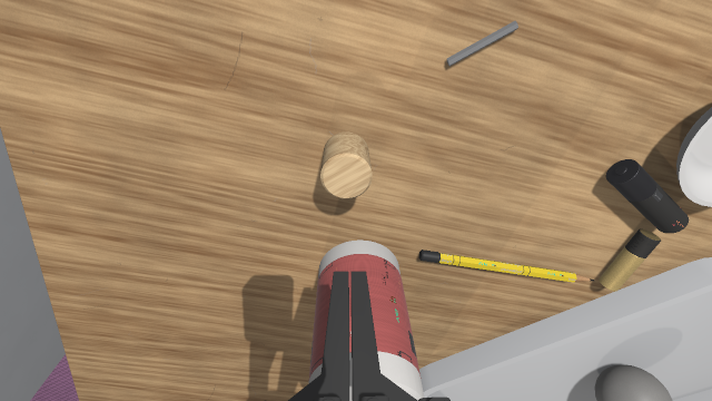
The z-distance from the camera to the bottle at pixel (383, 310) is 8 inches.
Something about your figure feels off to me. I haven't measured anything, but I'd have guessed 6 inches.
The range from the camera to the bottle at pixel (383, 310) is 8 inches.
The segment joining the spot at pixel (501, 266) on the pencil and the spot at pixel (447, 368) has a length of 5 inches.
